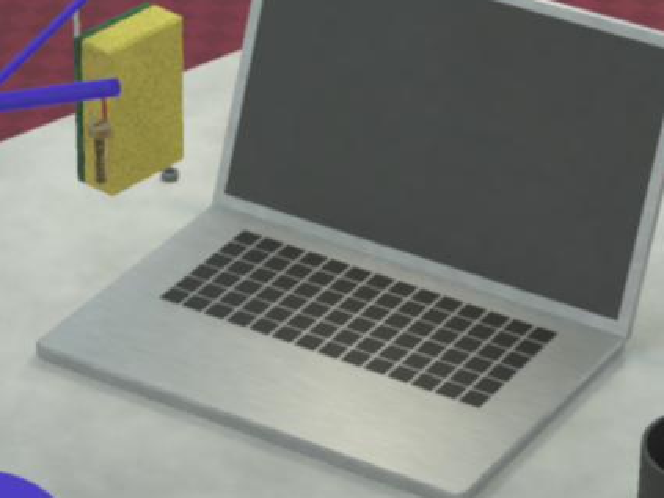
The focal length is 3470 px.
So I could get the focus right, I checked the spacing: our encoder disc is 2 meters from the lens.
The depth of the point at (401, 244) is 2.5 meters.
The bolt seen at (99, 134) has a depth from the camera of 2 meters.
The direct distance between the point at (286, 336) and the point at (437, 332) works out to 0.1 meters.
